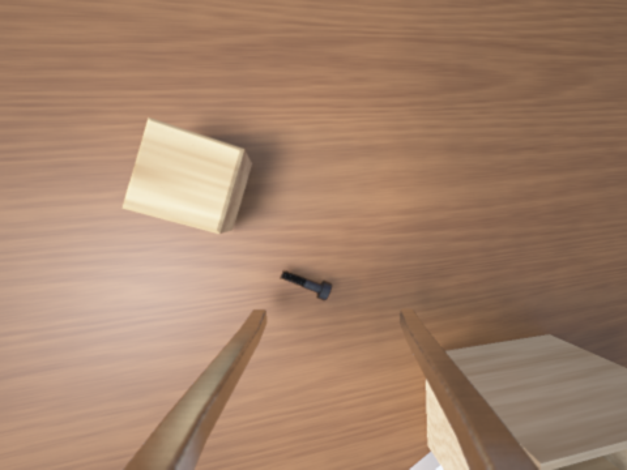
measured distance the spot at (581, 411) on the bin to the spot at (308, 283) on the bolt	14.4 cm.
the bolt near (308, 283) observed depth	16.9 cm.
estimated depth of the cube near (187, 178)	13 cm.
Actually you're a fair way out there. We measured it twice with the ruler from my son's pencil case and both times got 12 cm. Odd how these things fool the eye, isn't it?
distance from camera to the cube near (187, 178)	12 cm.
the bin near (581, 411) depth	11.2 cm.
